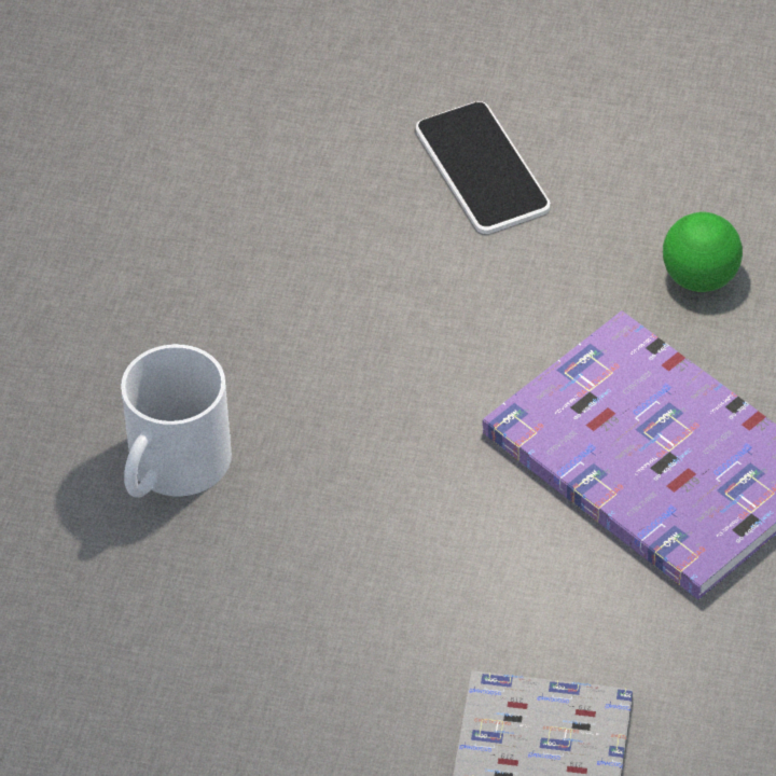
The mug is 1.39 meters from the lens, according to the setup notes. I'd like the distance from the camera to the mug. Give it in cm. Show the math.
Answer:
Distance ~ 139.0 cm (given)
There's nothing to calculate: the depth is 139.0 cm.
